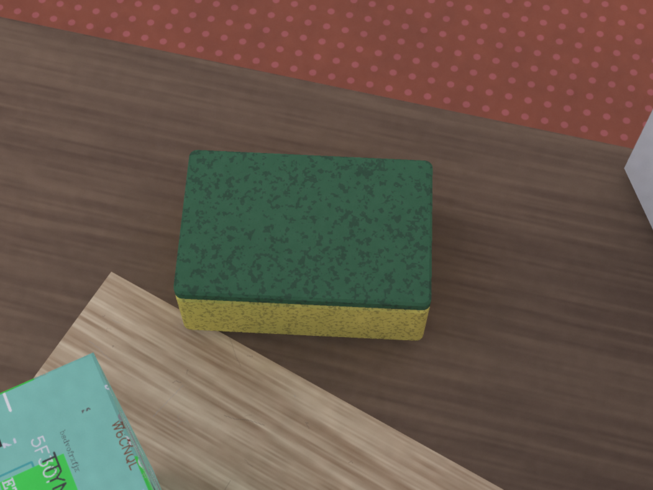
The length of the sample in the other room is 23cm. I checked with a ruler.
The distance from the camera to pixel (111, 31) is 167cm.
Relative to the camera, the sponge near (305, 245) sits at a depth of 44cm.
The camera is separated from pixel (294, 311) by 44cm.
